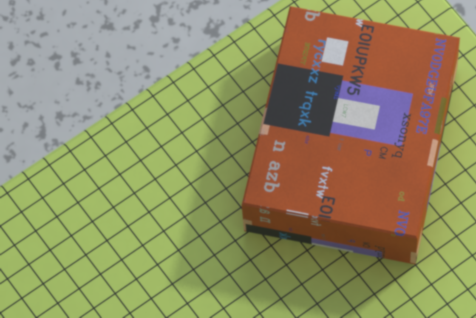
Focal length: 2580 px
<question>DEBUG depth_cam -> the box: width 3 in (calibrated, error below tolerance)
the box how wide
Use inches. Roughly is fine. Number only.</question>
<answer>3</answer>
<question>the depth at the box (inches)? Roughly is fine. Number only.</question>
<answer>43</answer>
